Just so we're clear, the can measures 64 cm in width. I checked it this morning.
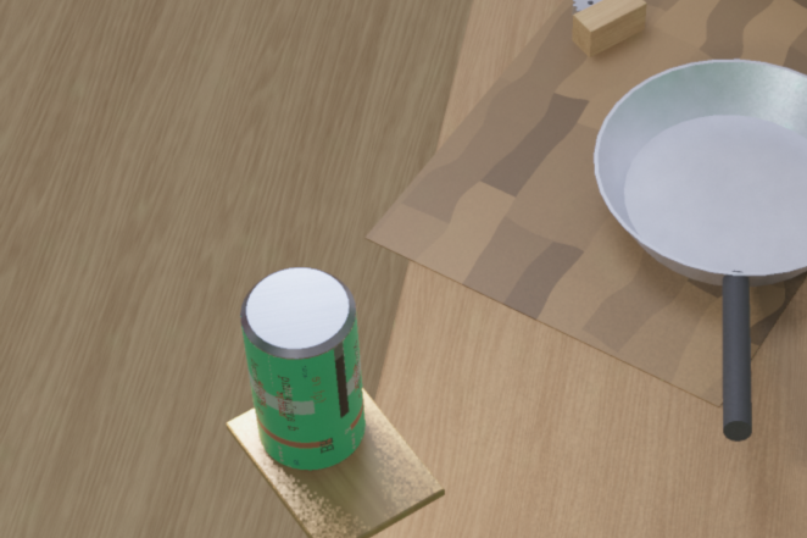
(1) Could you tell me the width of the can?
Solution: About 64 millimetres, going by the photo. Is 64 cm a typo?
